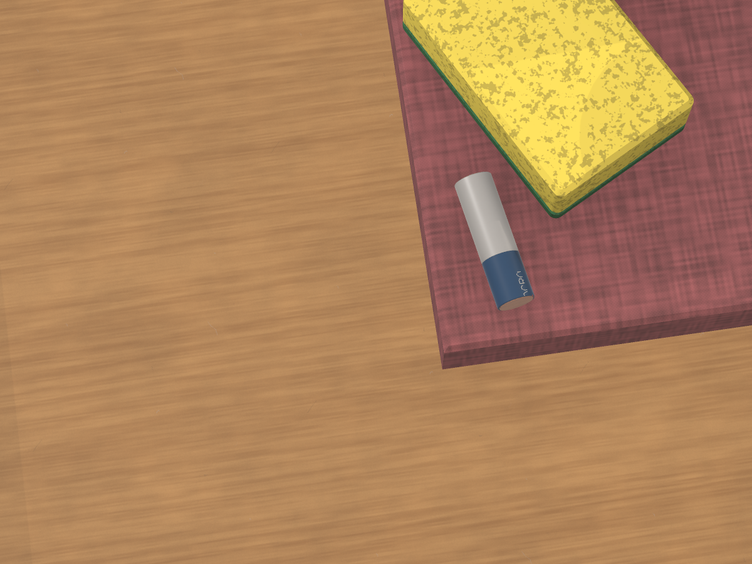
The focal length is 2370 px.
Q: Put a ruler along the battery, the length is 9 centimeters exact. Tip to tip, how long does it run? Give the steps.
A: Physical size ≈ 9.0 cm (your figure)
Answer: 9.0 cm
